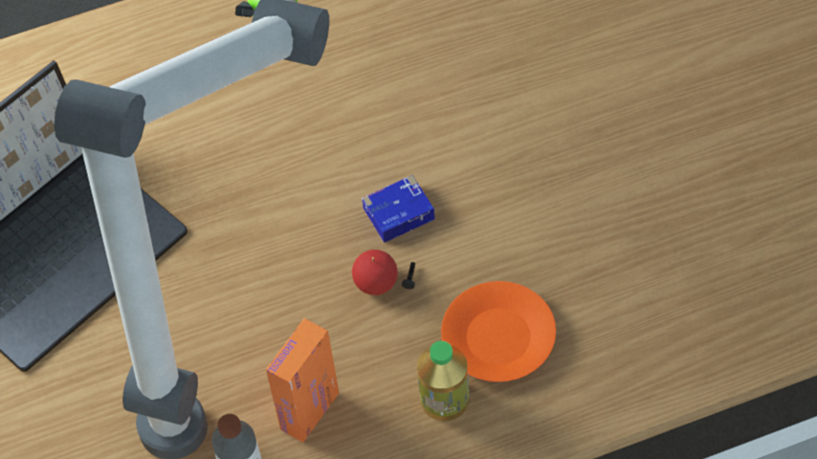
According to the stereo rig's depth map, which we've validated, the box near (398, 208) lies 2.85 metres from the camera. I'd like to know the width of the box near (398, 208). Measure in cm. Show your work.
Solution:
Depth ≈ 285.0 cm (as stated)
Opposite edges: (371, 221), (425, 196)
Size in pixels = sqrt((425 - 371)^2 + (221 - 196)^2) = 60 px
Focal length ≈ 1960 px
Actual size = depth * size in pixels / focal length = 285.0 * 60 / 1960 = 8.7 cm
